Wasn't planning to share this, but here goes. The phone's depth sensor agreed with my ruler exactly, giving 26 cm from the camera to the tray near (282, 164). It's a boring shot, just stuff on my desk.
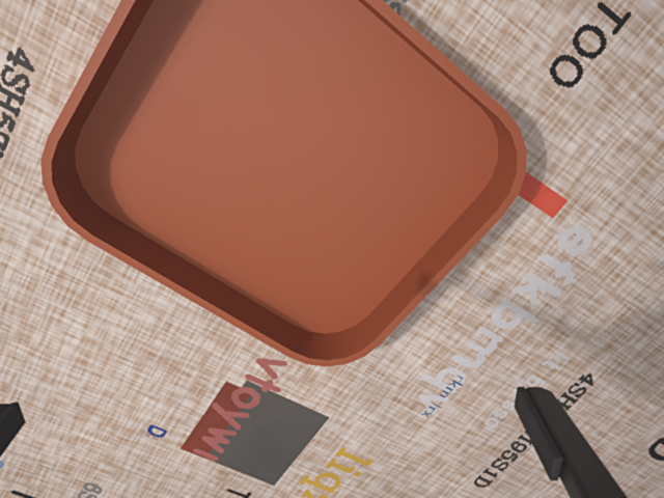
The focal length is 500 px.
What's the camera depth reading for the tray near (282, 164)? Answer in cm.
26 cm.

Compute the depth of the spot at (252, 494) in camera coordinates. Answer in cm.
37 cm.

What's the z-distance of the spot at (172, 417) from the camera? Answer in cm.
33 cm.

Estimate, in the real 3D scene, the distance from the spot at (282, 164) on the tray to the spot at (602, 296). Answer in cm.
21 cm.

